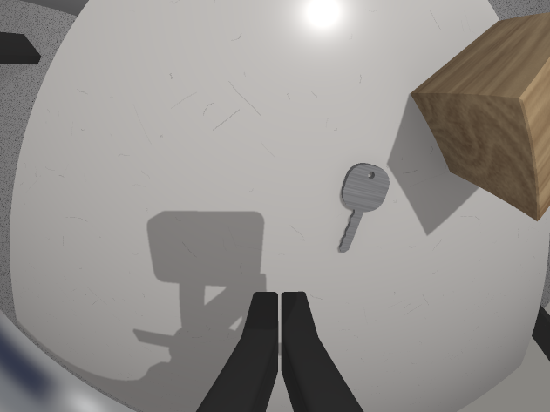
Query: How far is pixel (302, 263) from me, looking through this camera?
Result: About 14.7 cm
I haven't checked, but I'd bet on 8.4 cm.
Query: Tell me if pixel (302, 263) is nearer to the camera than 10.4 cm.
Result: Nope
